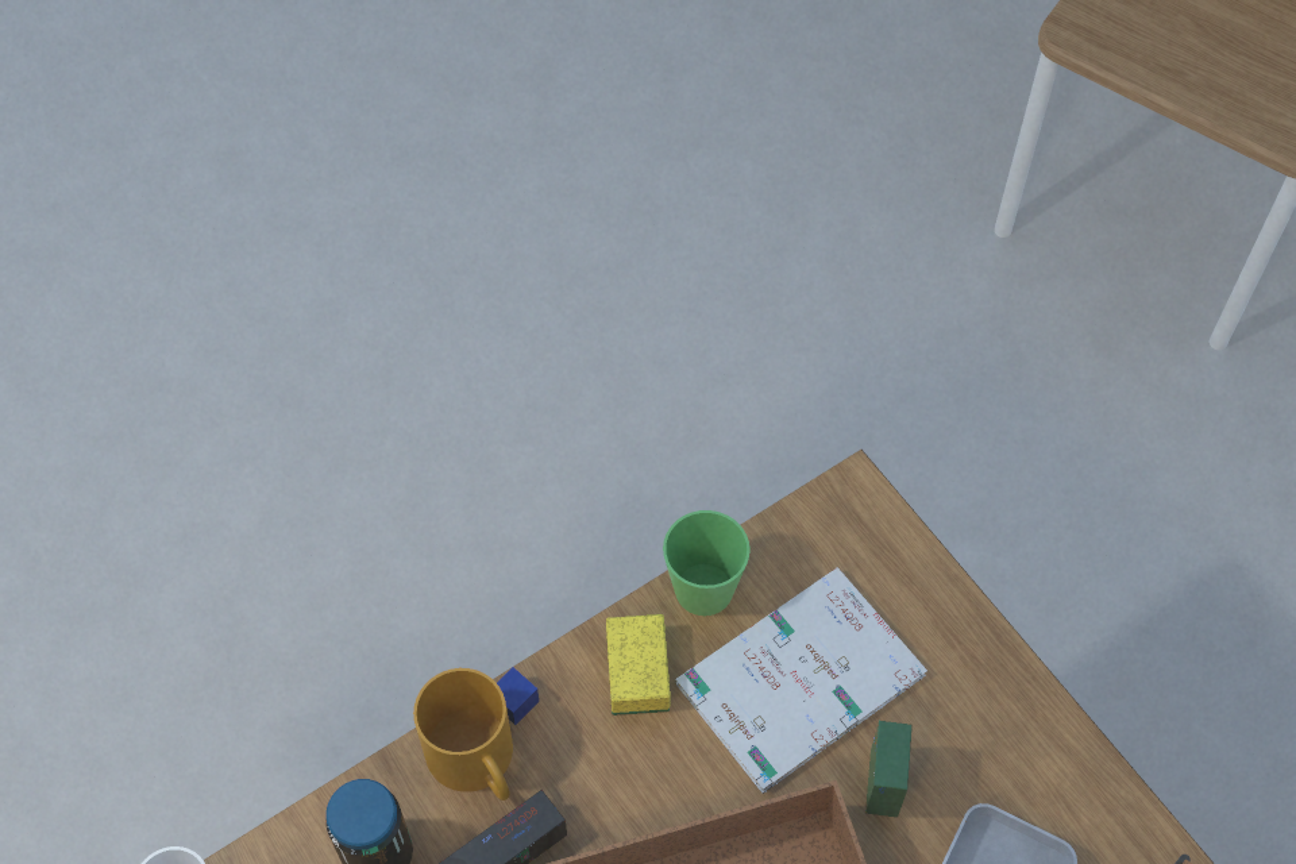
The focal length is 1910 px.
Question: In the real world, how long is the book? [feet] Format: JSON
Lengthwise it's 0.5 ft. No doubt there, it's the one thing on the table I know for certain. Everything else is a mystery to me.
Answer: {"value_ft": 0.5}

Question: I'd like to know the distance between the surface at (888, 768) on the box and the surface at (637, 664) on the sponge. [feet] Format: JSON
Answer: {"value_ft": 0.6}

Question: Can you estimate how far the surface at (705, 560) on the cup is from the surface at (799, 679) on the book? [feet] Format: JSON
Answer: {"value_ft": 0.4}

